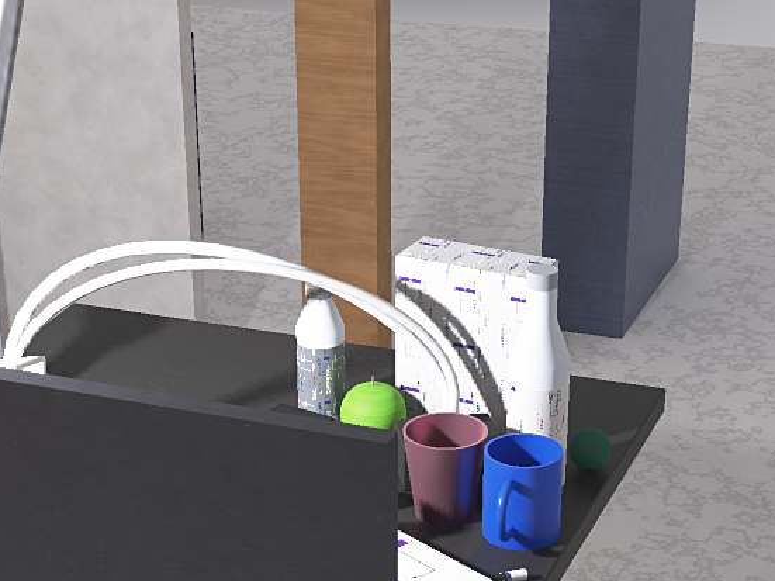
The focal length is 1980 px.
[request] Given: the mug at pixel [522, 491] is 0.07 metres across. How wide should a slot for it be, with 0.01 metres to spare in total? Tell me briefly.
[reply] That comes to 0.08 metres.
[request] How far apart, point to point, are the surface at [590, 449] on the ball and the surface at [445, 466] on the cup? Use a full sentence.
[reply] From the surface at [590, 449] on the ball to the surface at [445, 466] on the cup it is 0.19 metres.
